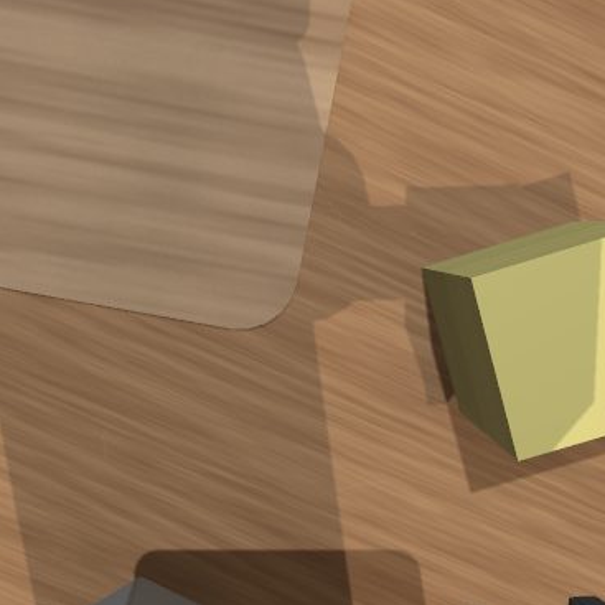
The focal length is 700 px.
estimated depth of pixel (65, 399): 6.9in.
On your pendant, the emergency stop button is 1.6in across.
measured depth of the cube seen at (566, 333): 5.7in.
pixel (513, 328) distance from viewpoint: 5.6in.
